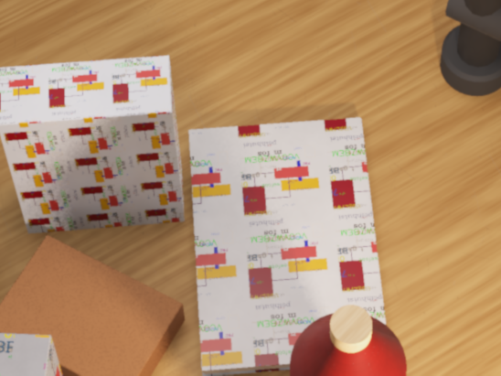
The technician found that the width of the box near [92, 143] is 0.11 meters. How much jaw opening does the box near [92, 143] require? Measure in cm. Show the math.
Real size: about 11.0 cm (given)
No estimate is needed, so the answer is 11.0 cm.
